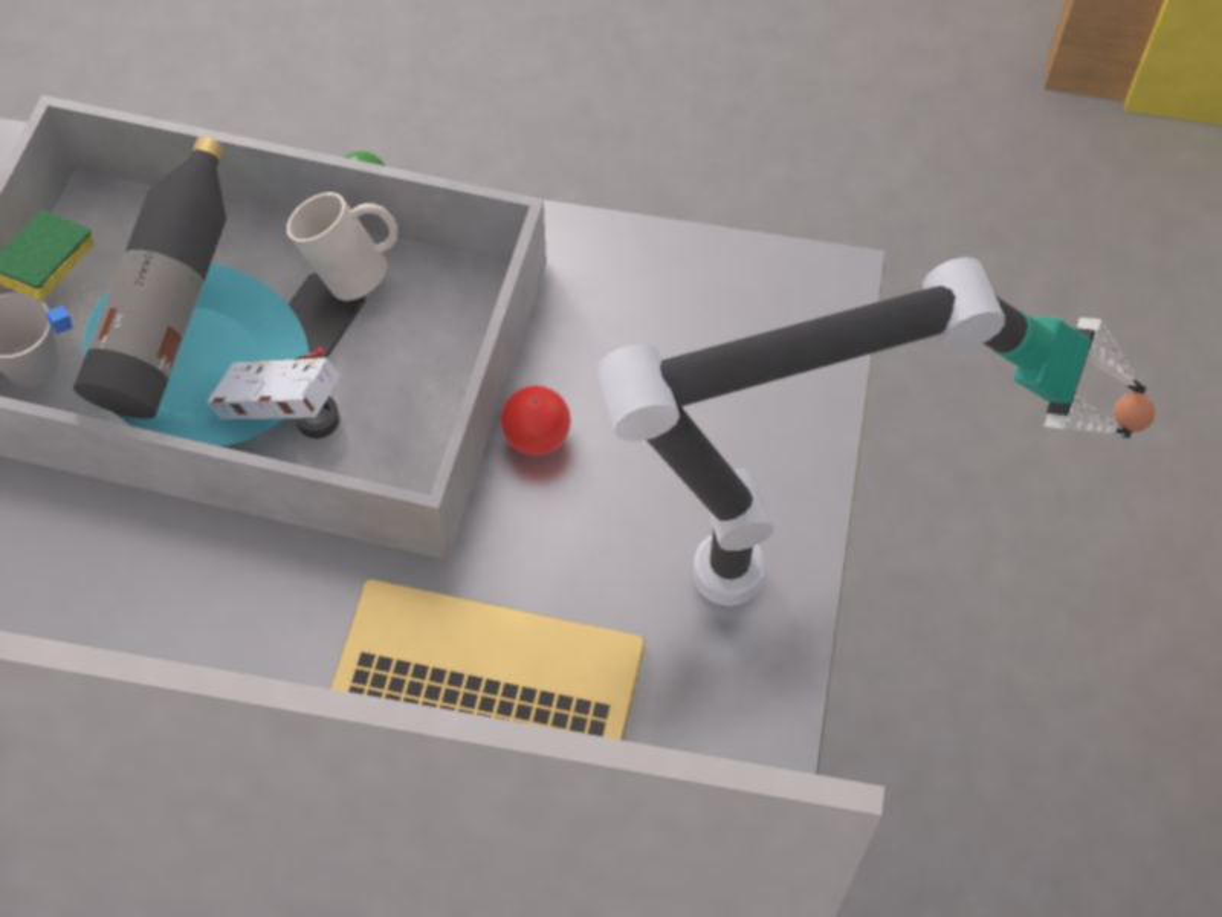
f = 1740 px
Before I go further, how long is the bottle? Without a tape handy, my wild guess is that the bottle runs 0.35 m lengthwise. 0.32 m
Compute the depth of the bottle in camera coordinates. 1.81 m
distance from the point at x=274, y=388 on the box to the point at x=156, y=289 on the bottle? 0.16 m
